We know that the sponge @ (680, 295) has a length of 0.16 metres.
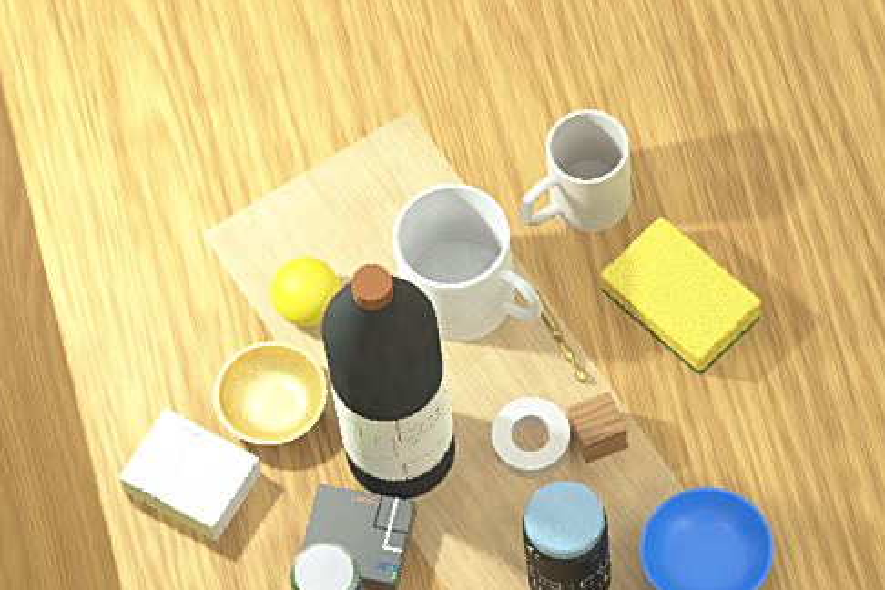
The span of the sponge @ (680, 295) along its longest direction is 0.16 metres.
